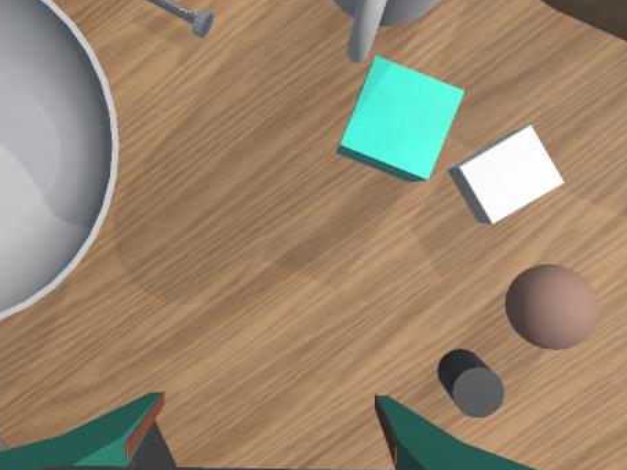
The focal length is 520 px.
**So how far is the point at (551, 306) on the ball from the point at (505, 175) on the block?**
approx. 6.7cm

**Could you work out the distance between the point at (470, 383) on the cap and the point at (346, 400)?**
approx. 7cm

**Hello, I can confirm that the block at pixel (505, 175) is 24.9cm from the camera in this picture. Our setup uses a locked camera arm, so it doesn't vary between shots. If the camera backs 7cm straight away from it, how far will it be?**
31.9cm

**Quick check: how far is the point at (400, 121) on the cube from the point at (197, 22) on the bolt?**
approx. 11.4cm

